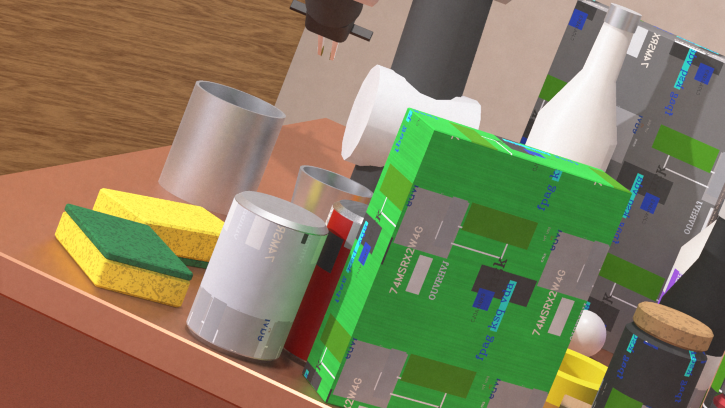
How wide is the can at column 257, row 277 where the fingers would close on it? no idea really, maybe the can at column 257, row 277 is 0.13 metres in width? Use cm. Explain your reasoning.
Distance ~ 197.3 cm
Opposite edges: (210, 259), (303, 295)
Size in pixels = sqrt((303 - 210)**2 + (295 - 259)**2) = 100 px
Focal length ~ 2690 px
Physical size = distance * size in pixels / focal length = 197.3 * 100 / 2690 = 7.3 cm
